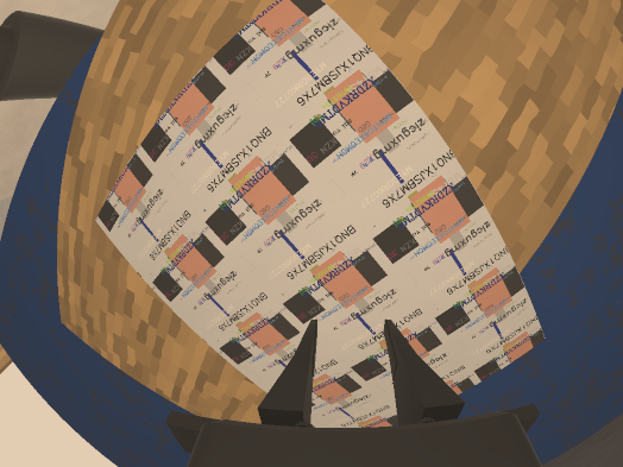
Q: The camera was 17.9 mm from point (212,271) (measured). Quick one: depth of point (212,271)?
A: It looks closer to 17.9 cm, so I'd double-check that 17.9 mm.
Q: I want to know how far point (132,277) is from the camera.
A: ~19.1 cm
